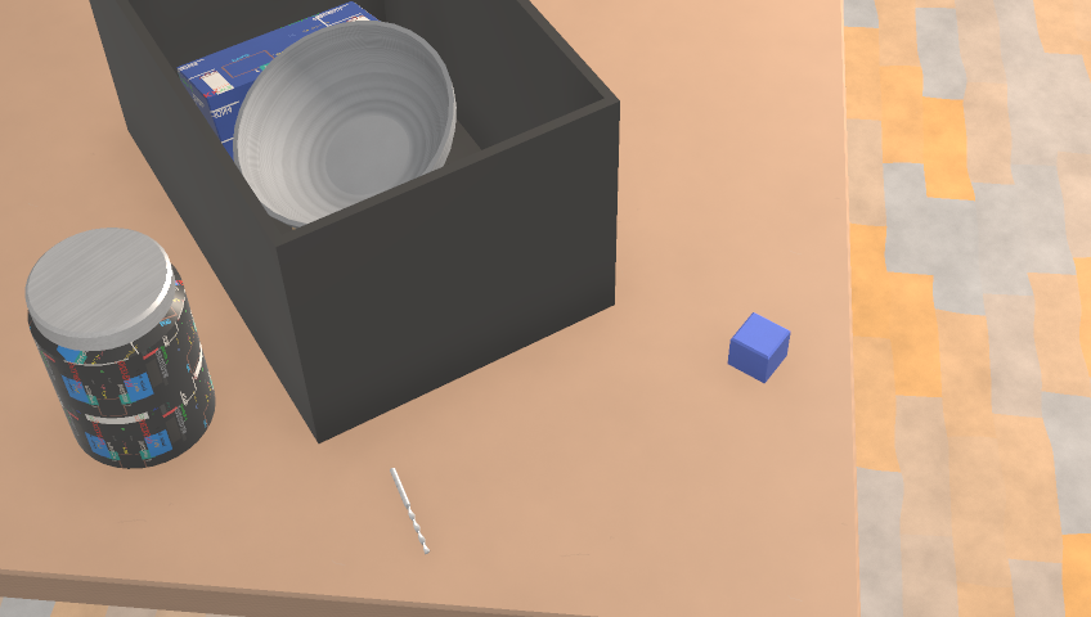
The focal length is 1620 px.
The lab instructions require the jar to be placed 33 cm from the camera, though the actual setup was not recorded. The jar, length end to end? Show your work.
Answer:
Depth ~ 88.6 cm
Opposite edges: (82, 233), (158, 462)
Size in the image = sqrt((158 - 82)**2 + (462 - 233)**2) = 241 px
Real size = depth * size in the image / focal length = 88.6 * 241 / 1620 = 13.2 cm
